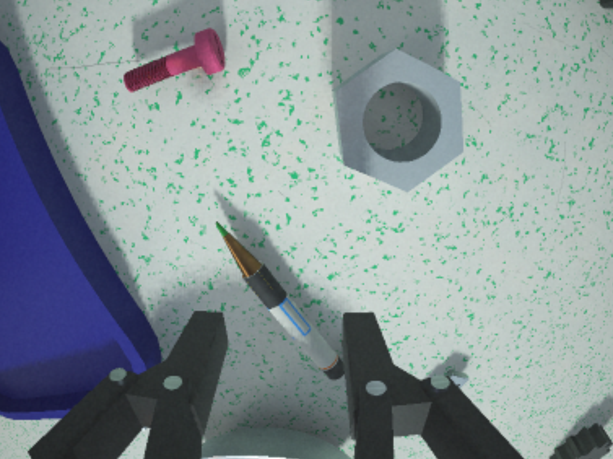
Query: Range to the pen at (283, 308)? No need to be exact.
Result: 14 cm from the camera.
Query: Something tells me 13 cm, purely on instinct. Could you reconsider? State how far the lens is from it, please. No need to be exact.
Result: Somewhere near 14 cm.
